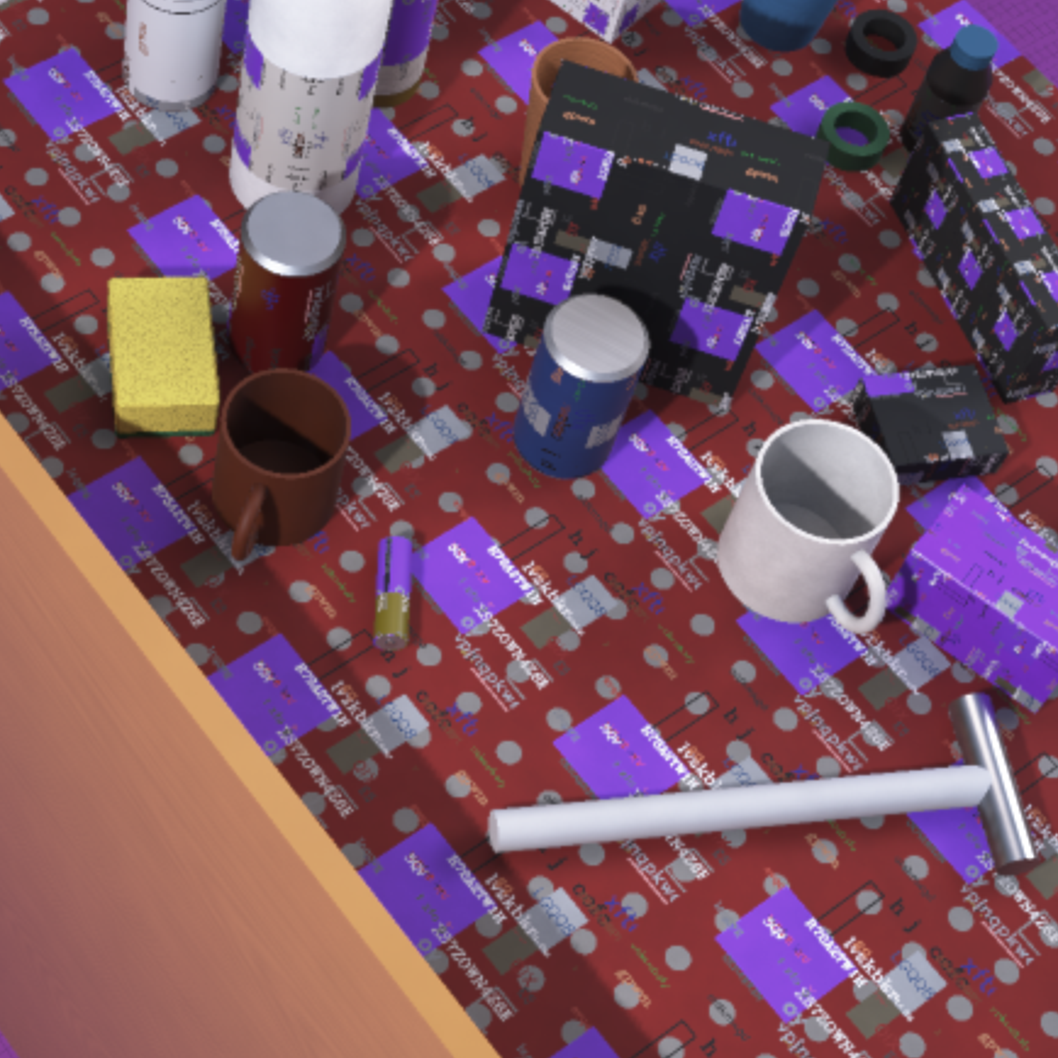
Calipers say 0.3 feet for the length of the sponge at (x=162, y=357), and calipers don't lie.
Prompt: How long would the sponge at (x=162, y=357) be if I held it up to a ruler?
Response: 0.3 feet

